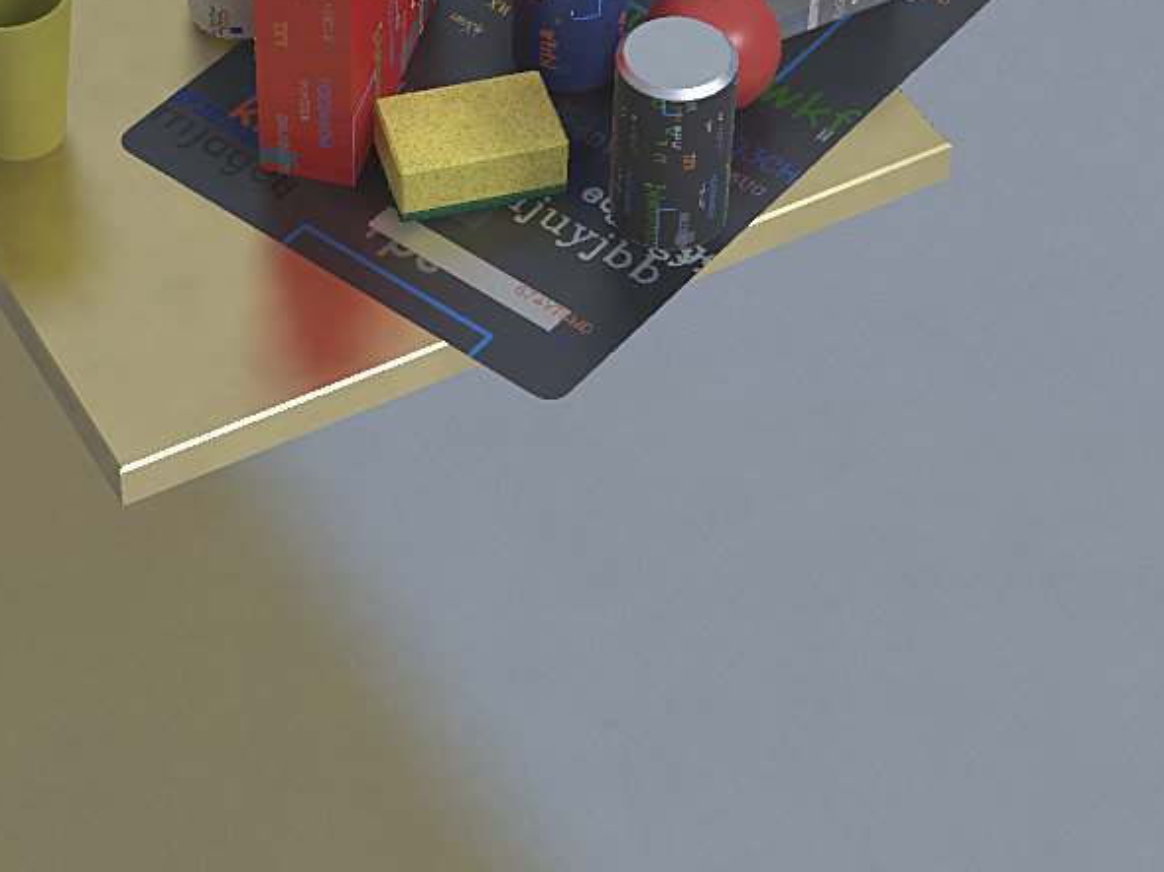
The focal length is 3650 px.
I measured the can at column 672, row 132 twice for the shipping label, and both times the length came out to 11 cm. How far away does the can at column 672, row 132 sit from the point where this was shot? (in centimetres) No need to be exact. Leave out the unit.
164
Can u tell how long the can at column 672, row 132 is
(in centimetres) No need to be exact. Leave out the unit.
11
